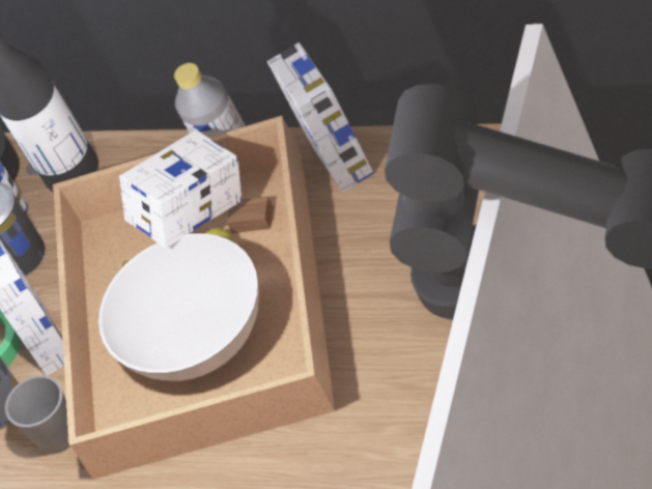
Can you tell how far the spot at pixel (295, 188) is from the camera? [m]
3.8 meters.
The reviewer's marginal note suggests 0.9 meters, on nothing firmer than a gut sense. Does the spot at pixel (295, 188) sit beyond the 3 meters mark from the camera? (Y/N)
Y.
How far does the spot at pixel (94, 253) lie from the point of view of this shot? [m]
3.9 meters.
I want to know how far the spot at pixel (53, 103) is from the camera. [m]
3.9 meters.
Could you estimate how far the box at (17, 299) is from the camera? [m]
3.7 meters.
